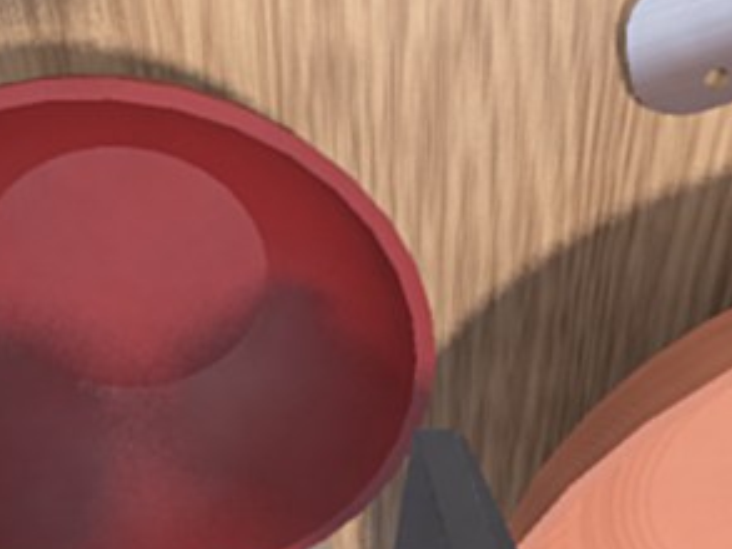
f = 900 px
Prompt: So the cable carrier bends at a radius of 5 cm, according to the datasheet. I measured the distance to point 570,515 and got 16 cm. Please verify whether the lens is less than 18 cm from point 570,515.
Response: yes

